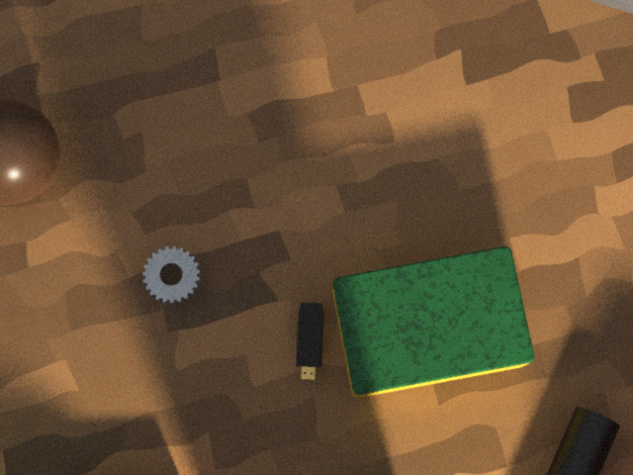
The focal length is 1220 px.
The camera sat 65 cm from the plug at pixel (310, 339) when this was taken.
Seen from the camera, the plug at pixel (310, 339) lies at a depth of 65 cm.
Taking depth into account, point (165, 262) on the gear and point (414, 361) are 14.4 cm apart.
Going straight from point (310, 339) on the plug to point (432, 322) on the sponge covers 6.8 cm.
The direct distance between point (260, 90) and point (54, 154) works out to 12 cm.
